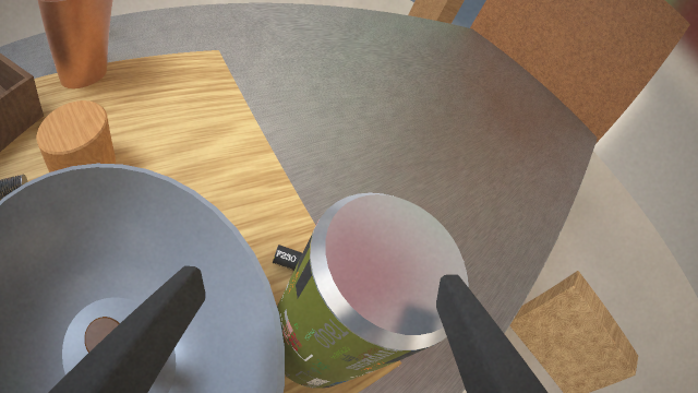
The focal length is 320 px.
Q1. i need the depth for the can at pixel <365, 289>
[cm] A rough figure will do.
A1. The distance between the lens and the can at pixel <365, 289> is 10 centimeters.

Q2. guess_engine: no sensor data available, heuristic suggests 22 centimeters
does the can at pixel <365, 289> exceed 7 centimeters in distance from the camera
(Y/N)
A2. Y

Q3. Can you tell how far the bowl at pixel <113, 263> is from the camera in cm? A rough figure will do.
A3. The z-distance from the camera to the bowl at pixel <113, 263> is 17 centimeters.

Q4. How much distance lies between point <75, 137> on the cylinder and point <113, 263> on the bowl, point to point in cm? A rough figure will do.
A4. Measured point to point, point <75, 137> on the cylinder and point <113, 263> on the bowl are 10 centimeters apart.

